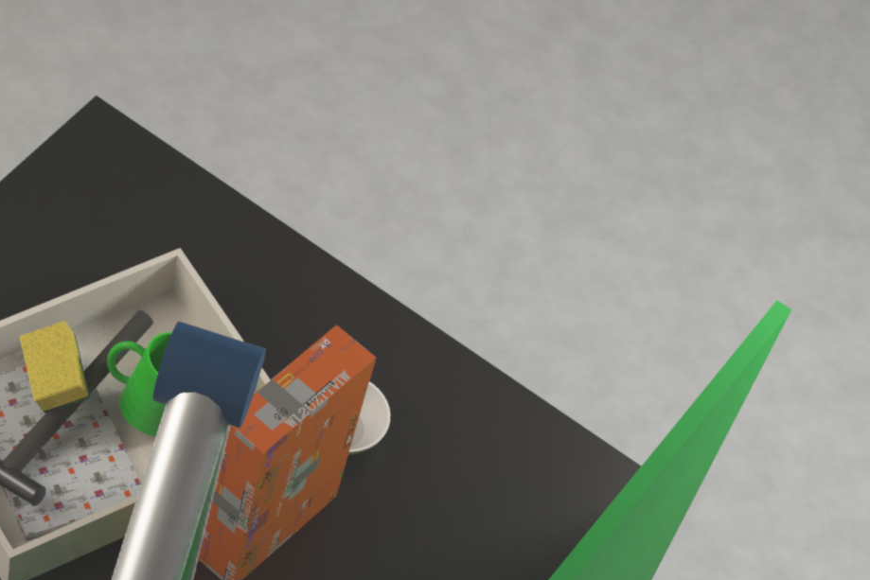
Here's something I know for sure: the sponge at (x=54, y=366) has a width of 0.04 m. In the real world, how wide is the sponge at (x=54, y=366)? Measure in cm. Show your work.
Actual size ≈ 4.0 cm (your figure)
There's nothing to calculate: the width is 4.0 cm.
